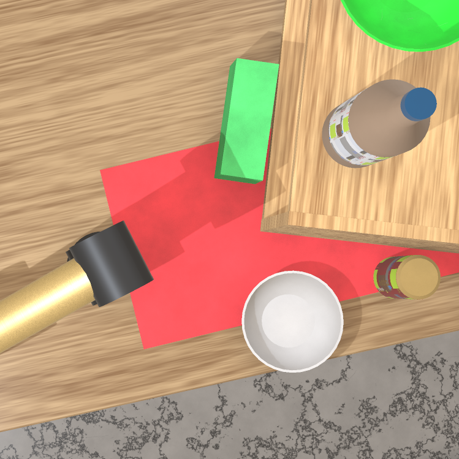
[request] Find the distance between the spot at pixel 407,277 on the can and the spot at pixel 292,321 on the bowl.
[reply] 0.18 meters
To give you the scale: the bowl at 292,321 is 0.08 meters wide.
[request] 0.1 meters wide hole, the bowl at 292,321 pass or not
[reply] yes
